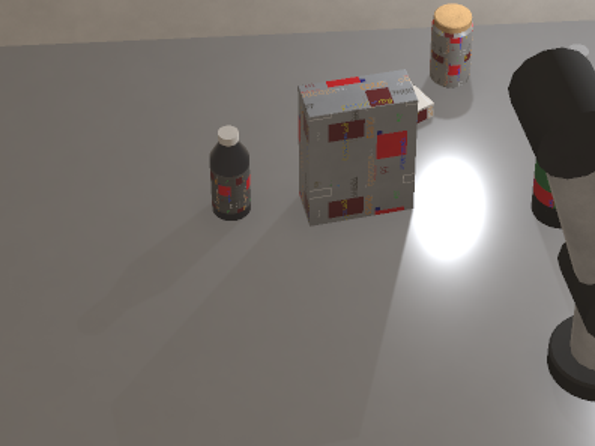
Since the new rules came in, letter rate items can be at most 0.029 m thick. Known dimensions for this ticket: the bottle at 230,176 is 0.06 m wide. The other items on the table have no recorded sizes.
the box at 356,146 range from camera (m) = 3.17
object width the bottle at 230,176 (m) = 0.06
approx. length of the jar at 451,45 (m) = 0.15
